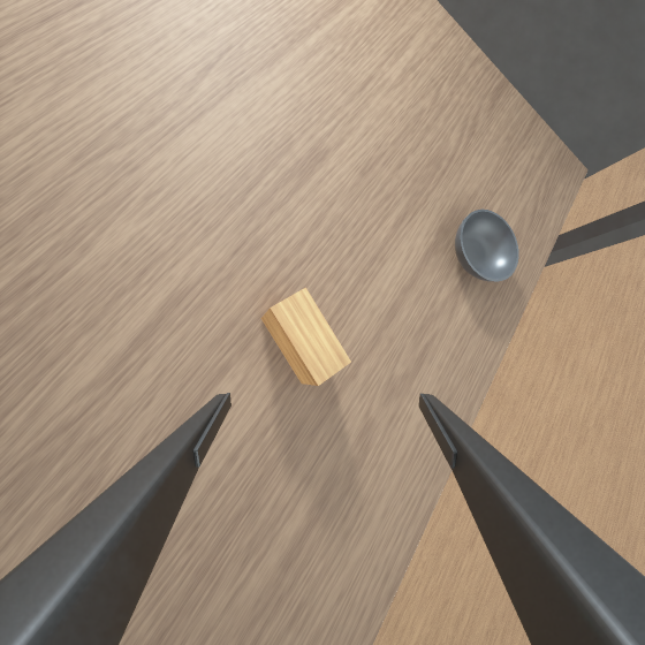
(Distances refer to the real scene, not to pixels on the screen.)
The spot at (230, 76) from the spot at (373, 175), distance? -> 18.8 cm
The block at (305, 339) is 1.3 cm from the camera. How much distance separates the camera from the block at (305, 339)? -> Roughly 26.1 cm. The 1.3 cm figure must have the wrong number or unit.
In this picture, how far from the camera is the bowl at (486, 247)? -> 41.4 cm
